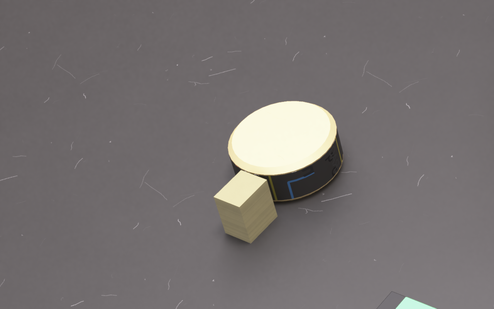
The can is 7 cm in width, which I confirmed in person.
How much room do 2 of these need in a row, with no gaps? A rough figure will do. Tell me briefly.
That comes to 14 cm.

